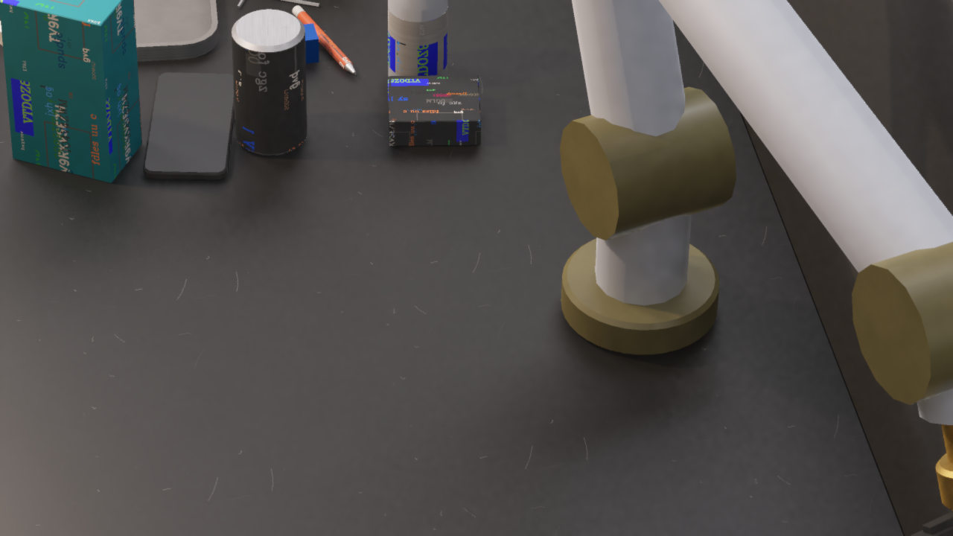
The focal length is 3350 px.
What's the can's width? 0.2 ft
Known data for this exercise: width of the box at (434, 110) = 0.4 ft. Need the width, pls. 0.4 ft
